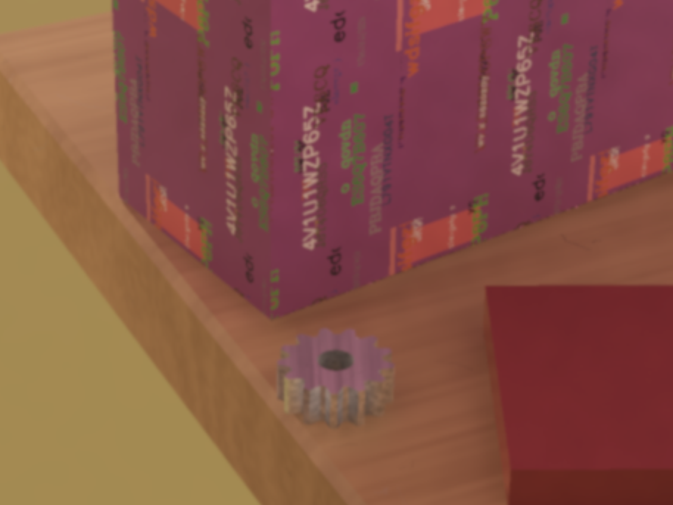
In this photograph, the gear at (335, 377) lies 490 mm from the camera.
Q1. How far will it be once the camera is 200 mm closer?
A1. That would be 290 mm.

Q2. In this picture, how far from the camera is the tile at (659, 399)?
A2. That's 483 mm.

